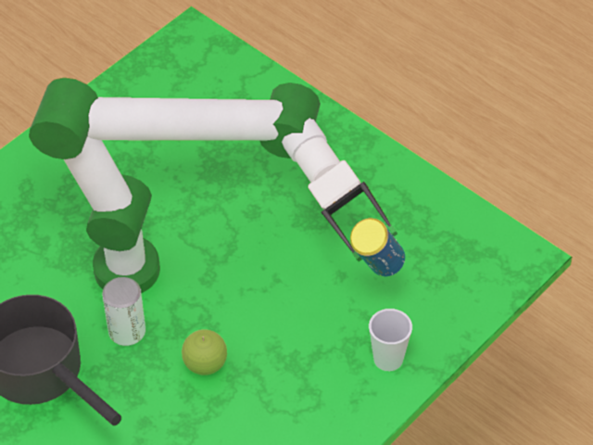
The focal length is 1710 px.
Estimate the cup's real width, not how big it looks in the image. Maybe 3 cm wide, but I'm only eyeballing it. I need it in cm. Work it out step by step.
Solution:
Distance from the camera ≈ 292.0 cm
Edge pixels: (371, 339), (408, 339)
Size in the image = 408 - 371 = 37 px
Real size = distance from the camera * size in the image / focal length = 292.0 * 37 / 1710 = 6.3 cm
